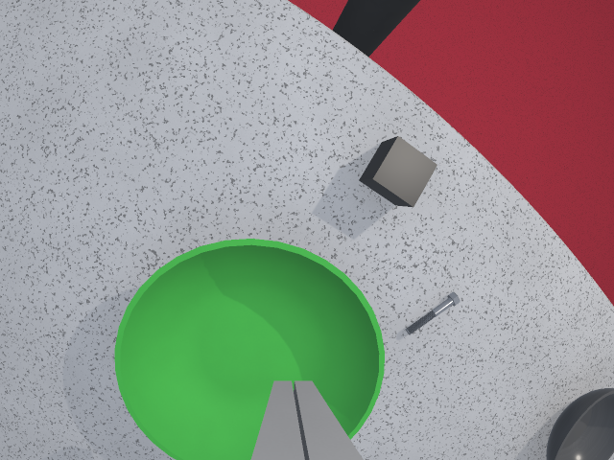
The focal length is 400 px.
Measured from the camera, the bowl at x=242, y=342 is 8.5 inches away.
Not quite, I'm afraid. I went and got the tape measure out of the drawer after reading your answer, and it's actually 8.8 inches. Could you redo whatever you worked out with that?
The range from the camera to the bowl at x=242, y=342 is 8.8 inches.
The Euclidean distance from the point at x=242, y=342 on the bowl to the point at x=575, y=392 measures 11.5 inches.
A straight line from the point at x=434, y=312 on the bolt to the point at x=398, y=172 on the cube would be 3.7 inches long.
